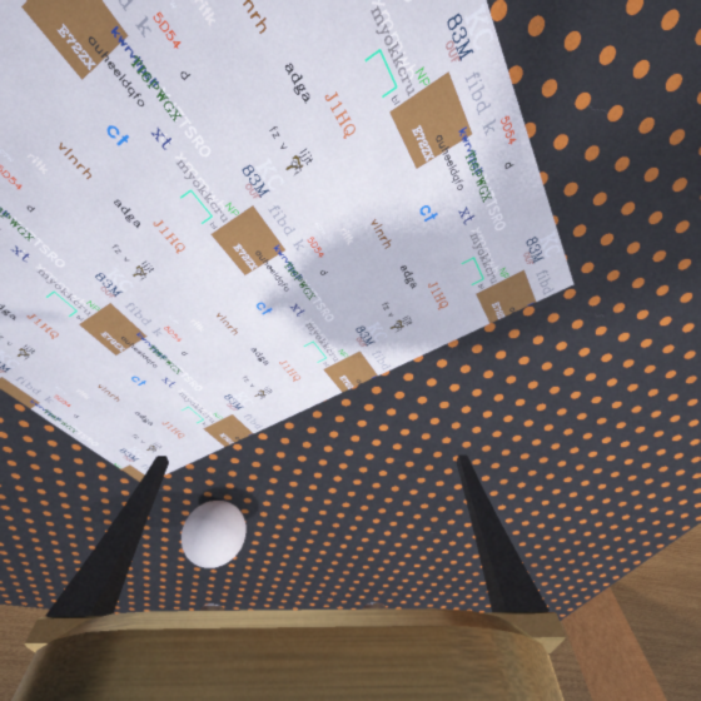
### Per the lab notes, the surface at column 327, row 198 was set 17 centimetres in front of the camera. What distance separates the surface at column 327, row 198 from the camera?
Seen from the camera, the surface at column 327, row 198 lies at a depth of 17 centimetres.

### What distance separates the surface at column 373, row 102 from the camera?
Measured from the camera, the surface at column 373, row 102 is 15 centimetres away.

